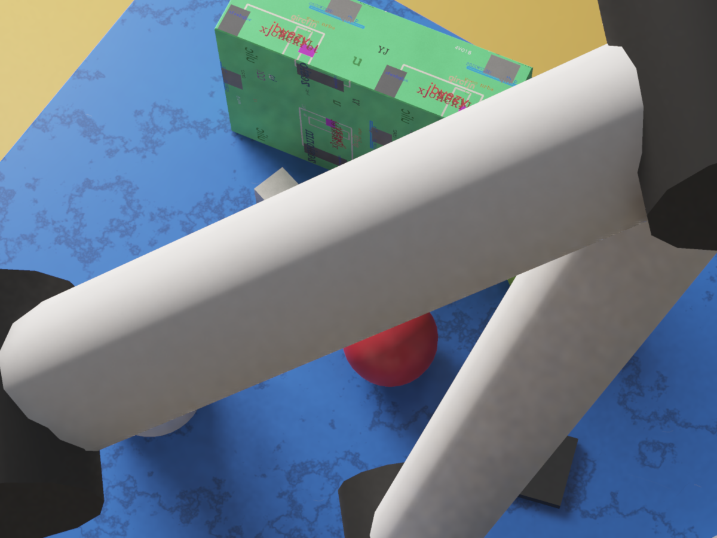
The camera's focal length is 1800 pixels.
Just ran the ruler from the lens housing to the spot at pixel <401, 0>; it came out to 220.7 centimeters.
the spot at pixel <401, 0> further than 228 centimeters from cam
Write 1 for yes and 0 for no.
0

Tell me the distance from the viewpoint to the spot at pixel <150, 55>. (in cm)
Approximately 131.8 centimeters.

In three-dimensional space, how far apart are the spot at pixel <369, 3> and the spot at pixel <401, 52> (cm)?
Approximately 19 centimeters.

